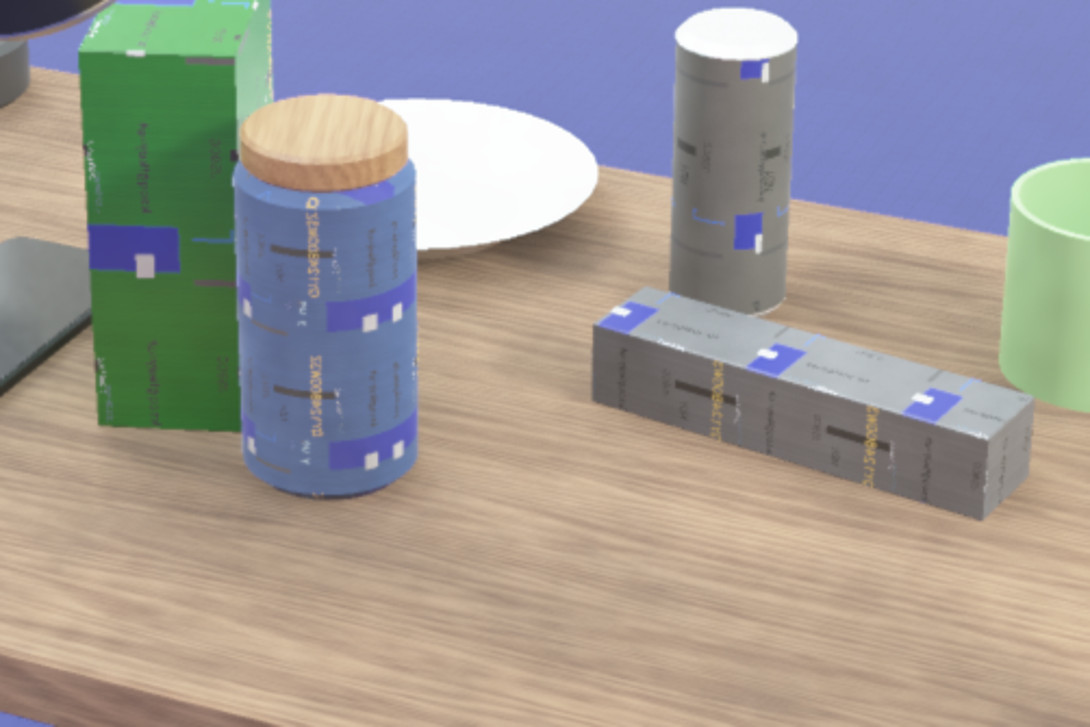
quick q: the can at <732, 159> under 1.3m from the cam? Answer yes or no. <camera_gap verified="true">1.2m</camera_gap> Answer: yes
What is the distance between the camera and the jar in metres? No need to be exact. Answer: 1.1
